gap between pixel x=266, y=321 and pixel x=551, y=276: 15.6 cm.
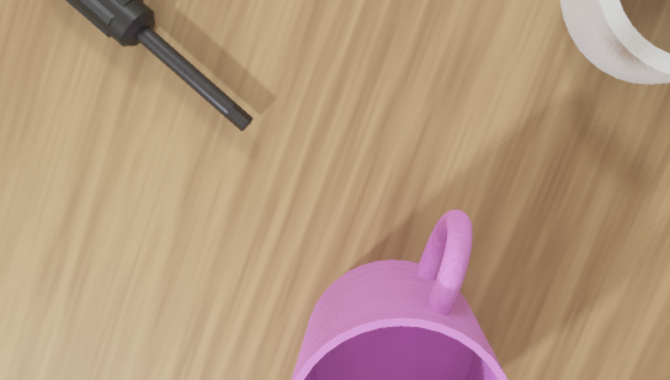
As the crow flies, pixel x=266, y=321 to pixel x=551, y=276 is 15.6 cm.
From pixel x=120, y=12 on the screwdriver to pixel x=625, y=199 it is 27 cm.
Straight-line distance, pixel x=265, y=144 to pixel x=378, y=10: 9 cm.
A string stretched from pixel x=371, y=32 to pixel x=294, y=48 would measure 4 cm.
